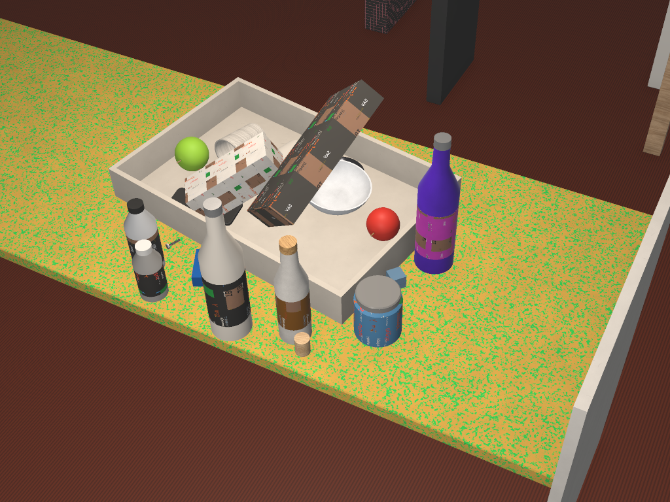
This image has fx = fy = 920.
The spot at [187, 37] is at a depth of 12.7 feet.
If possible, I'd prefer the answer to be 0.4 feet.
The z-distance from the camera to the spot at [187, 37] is 12.7 feet.
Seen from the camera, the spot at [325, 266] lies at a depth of 5.8 feet.
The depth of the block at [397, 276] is 5.6 feet.
